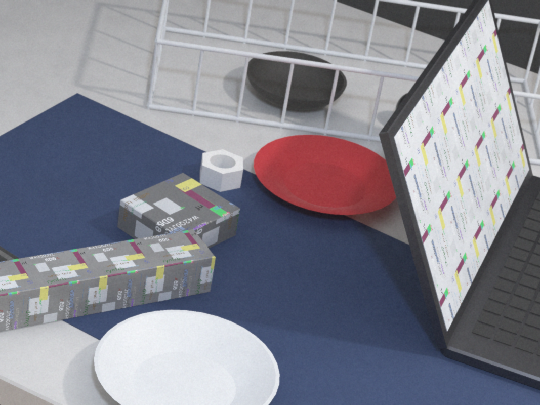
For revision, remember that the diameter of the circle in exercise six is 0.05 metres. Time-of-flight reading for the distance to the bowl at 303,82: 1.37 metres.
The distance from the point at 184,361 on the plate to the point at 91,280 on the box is 0.08 metres.
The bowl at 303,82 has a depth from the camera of 1.37 metres.
